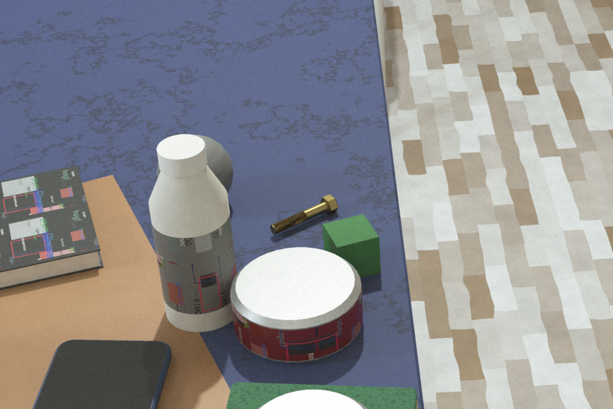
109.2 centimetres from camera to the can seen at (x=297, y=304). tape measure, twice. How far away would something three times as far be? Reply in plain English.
That would be 327.6 centimetres.
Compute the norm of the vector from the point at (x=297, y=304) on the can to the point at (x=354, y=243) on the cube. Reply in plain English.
A string stretched from the point at (x=297, y=304) on the can to the point at (x=354, y=243) on the cube would measure 10.4 centimetres.
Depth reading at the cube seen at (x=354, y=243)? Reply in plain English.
The distance between the lens and the cube seen at (x=354, y=243) is 117 centimetres.
